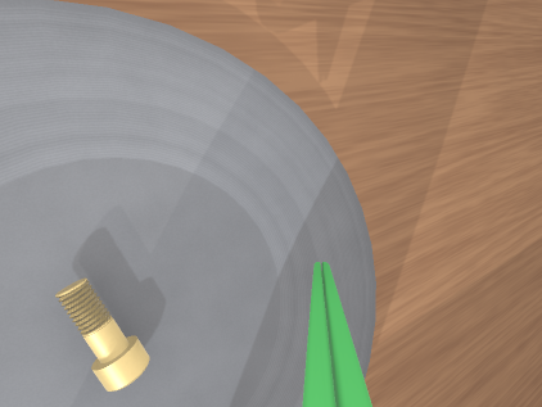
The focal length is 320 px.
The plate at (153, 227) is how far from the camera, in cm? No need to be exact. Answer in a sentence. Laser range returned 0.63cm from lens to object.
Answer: 0.63cm can't be right. It looks like about 15cm.
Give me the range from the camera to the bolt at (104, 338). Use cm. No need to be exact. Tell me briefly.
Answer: Estimated at 13cm.
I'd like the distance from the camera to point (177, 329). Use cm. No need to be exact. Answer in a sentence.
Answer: Its depth is about 16cm.
